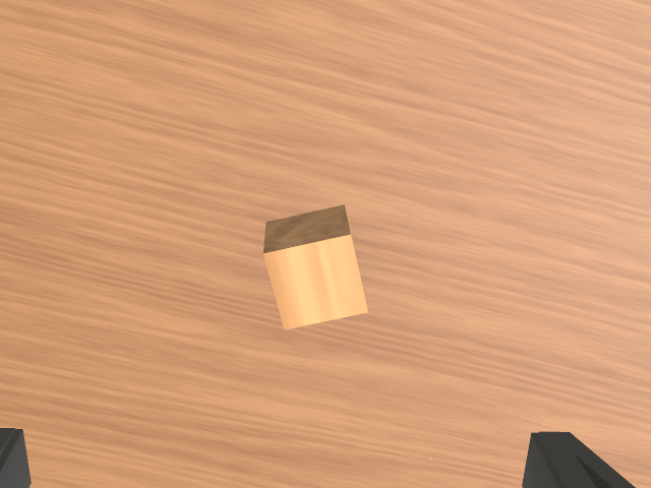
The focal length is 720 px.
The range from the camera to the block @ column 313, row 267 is 6.7 inches.
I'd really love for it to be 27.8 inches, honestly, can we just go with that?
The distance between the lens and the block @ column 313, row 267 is 6.7 inches.
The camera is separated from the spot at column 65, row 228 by 7.4 inches.
